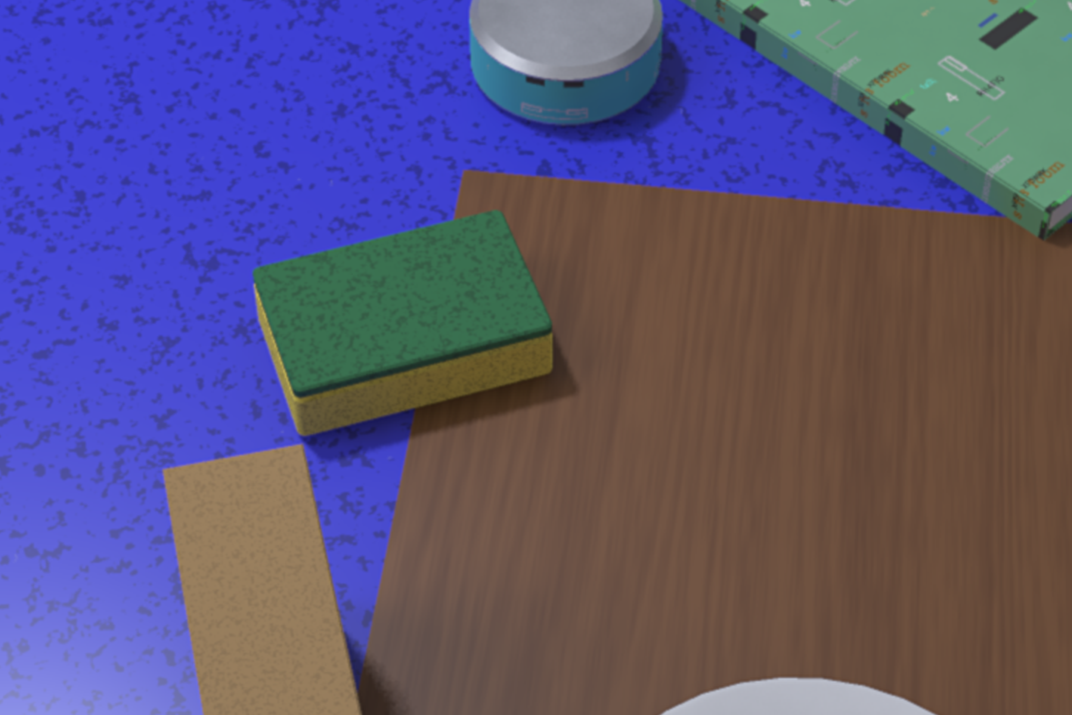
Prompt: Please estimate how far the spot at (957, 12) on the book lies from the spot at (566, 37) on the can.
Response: 18.1 cm

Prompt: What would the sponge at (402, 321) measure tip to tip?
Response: 10.8 cm

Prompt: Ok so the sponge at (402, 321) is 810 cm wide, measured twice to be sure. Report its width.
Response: 810 cm can't be right. It looks like about 7.2 cm.

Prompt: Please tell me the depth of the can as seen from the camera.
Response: 107.4 cm

